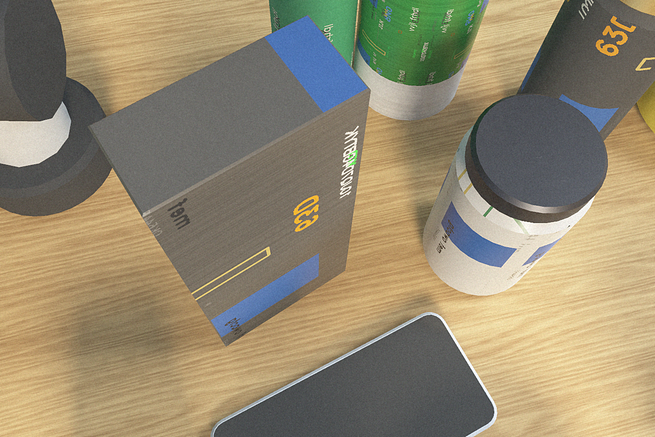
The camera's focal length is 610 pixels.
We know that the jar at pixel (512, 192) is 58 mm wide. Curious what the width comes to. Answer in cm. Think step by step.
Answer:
True size = 5.8 cm (from the question)
There's nothing to calculate: the width is 5.8 cm.
